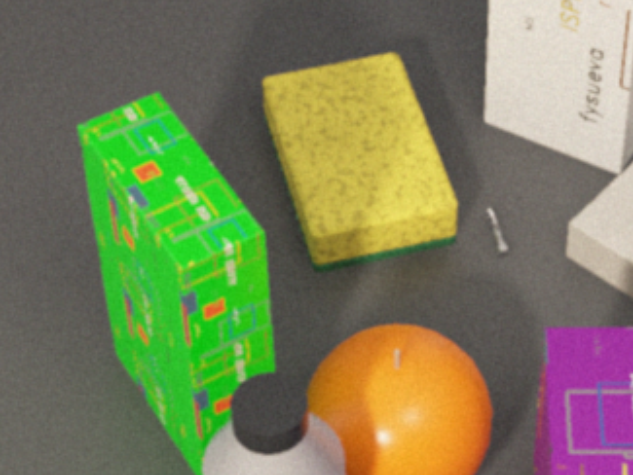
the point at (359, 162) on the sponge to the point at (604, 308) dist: 14 centimetres
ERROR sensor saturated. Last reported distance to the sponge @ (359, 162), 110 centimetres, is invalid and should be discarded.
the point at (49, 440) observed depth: 95 centimetres
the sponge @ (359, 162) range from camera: 101 centimetres
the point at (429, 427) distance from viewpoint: 86 centimetres
